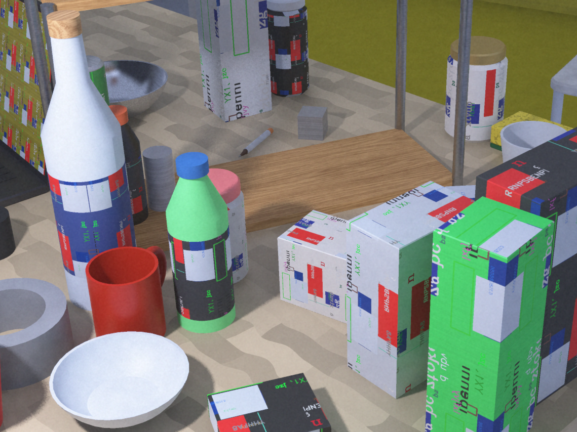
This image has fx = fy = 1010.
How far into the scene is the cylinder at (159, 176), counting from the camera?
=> 1162 millimetres.
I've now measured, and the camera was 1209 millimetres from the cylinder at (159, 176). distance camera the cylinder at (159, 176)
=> 1209 millimetres.
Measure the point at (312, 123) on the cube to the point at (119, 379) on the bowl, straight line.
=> 555 millimetres.
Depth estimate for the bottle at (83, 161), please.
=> 986 millimetres.
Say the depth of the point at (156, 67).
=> 1546 millimetres.
